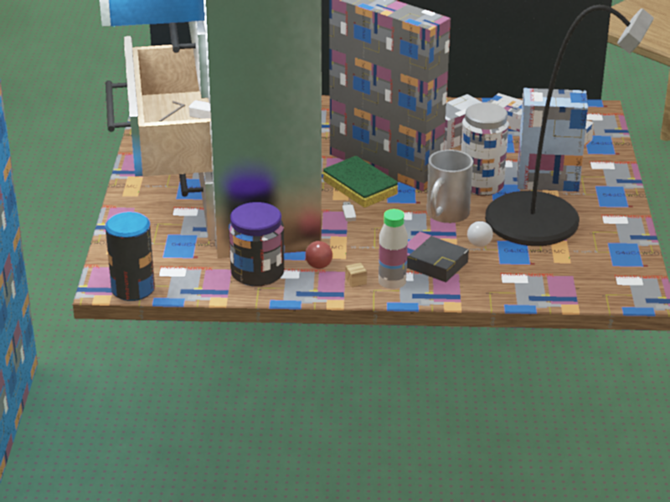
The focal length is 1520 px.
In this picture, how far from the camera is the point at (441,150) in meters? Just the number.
2.54
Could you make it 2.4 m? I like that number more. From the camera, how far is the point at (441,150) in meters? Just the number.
2.54
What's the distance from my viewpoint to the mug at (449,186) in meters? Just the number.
2.42
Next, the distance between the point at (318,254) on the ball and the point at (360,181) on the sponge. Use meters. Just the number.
0.24
